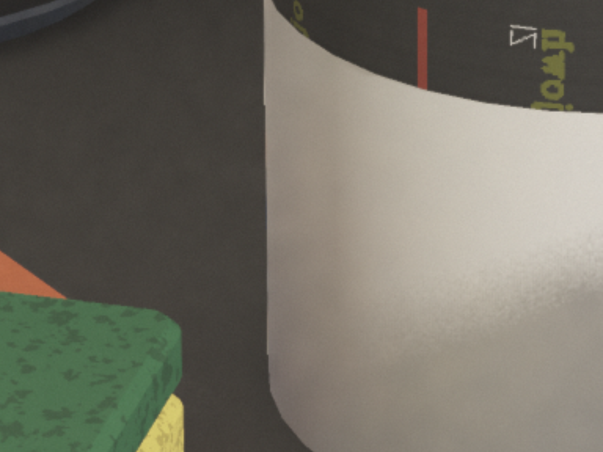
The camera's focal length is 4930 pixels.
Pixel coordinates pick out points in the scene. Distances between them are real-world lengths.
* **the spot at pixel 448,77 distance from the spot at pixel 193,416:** 5 cm
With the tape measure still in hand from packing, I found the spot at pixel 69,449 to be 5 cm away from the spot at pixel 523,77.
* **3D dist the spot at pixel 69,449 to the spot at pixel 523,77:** 5 cm
